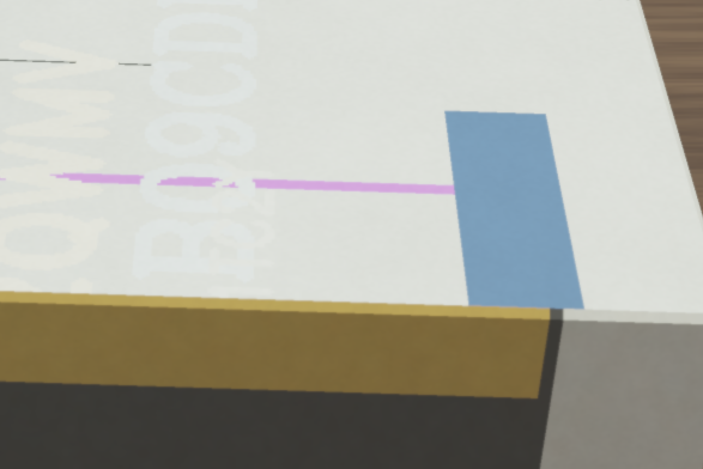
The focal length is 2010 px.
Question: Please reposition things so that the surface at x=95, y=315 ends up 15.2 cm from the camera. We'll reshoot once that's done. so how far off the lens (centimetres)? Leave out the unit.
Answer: 20.2

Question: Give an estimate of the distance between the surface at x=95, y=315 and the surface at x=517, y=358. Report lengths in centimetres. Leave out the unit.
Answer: 4.3

